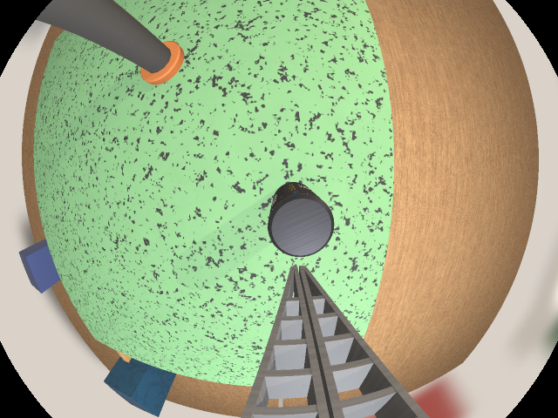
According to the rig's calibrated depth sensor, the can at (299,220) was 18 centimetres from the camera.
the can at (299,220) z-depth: 18 centimetres.
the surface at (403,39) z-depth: 82.4 centimetres.
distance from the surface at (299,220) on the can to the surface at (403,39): 172 centimetres.
